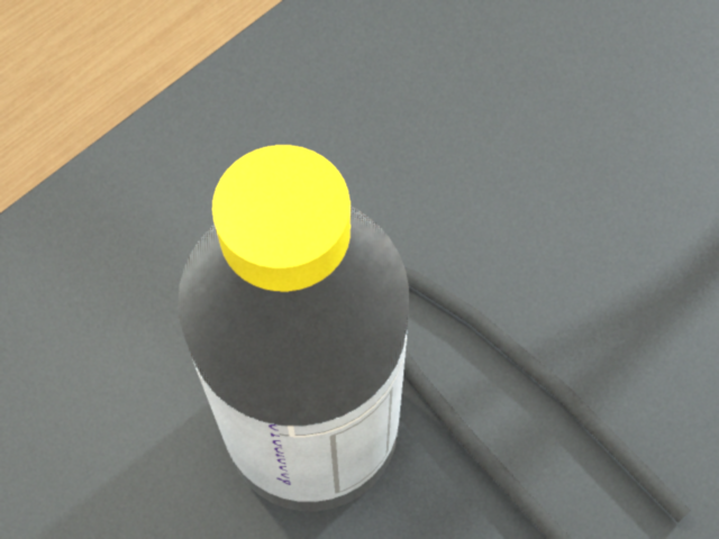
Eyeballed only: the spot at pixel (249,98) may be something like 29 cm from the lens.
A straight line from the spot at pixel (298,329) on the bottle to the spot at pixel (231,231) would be 3.4 cm long.
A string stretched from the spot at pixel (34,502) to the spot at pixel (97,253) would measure 9.4 cm.
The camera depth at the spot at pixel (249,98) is 47.3 cm.
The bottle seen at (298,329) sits 28.3 cm from the camera.
